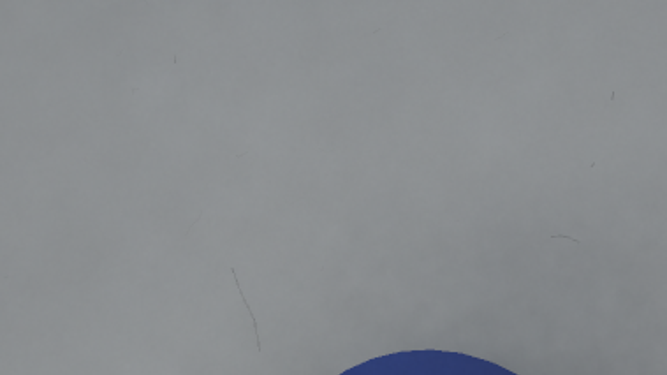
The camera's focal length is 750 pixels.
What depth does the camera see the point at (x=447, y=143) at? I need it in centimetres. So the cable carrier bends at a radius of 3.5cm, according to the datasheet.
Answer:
23.1cm.
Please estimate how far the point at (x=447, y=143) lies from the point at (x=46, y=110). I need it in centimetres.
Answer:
16cm.
